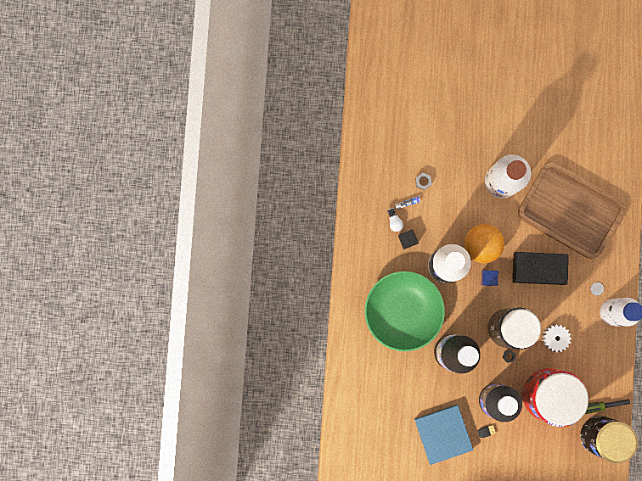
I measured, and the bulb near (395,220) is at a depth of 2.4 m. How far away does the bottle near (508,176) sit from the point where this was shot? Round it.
The distance from the camera to the bottle near (508,176) is 2.3 m.
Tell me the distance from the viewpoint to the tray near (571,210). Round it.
The tray near (571,210) is at a depth of 2.4 m.
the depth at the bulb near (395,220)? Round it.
Seen from the camera, the bulb near (395,220) lies at a depth of 2.4 m.
